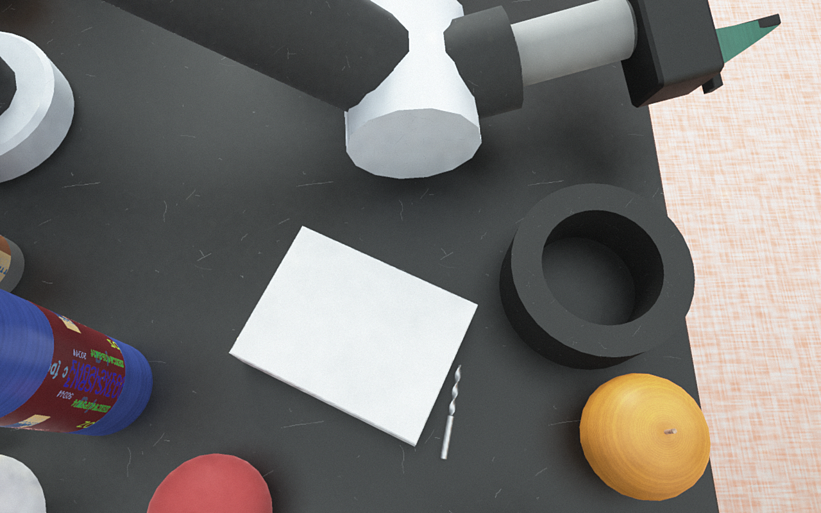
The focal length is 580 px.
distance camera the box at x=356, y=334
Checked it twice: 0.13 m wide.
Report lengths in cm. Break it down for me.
True size: about 13.0 cm, as given
Opposite edges: (267, 287), (446, 375)
Size in pixels = sqrt((446 - 267)^2 + (375 - 287)^2) = 199 px
Distance = focal length * true size / size in pixels = 580 * 13.0 / 199 = 37.9 cm
